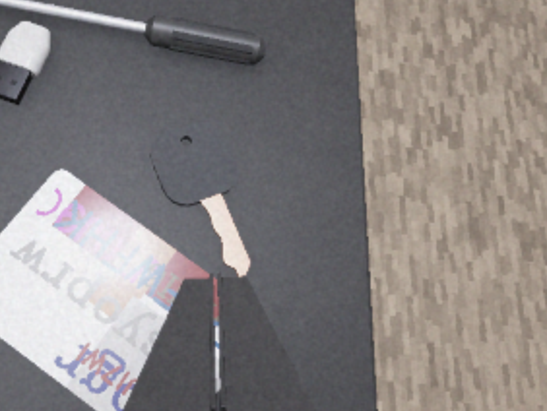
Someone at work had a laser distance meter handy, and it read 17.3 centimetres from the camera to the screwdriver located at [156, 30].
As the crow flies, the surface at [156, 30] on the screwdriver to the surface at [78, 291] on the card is 8.9 centimetres.
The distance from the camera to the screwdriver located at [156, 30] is 17.3 centimetres.
